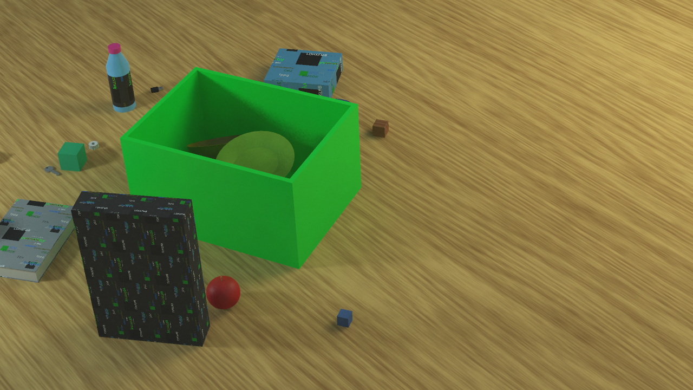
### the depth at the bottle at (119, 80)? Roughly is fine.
~2.9 m

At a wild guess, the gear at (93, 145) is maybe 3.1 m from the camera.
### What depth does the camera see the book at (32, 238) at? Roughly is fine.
~2.6 m

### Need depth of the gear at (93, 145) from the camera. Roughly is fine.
~2.9 m

